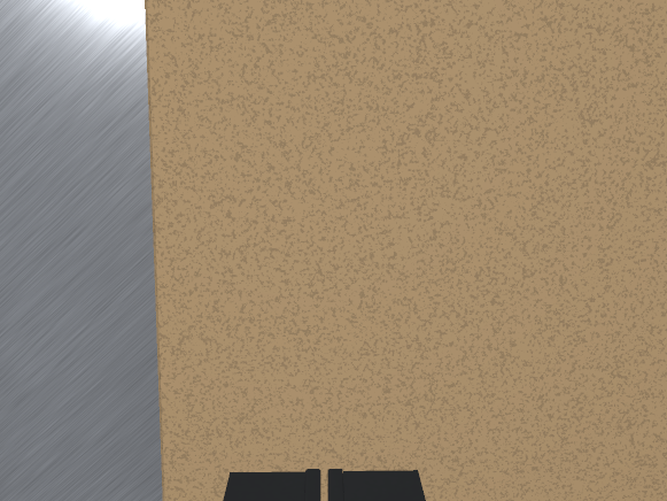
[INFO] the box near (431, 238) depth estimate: 145 mm.
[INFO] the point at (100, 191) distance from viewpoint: 165 mm.
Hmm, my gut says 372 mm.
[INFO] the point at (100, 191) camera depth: 165 mm.
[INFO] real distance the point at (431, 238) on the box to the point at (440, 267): 7 mm.
